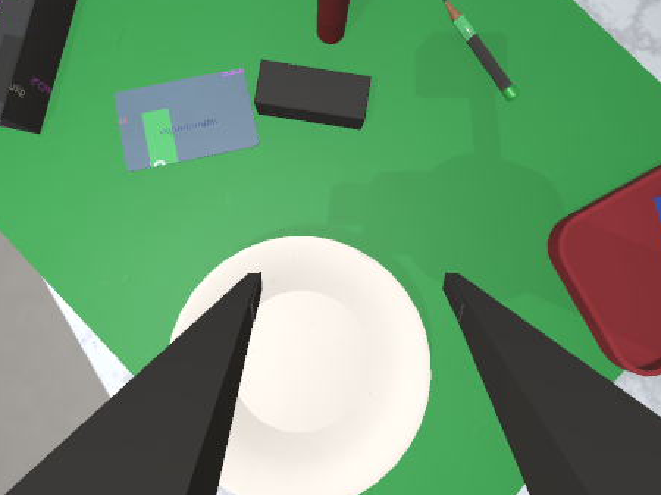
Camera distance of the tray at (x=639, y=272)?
It's 0.242 metres away.
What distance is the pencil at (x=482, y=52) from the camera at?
0.231 metres, roughly.
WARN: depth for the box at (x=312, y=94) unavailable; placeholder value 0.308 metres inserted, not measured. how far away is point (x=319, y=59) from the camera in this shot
Somewhere near 0.232 metres.
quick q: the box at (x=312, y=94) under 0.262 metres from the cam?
yes
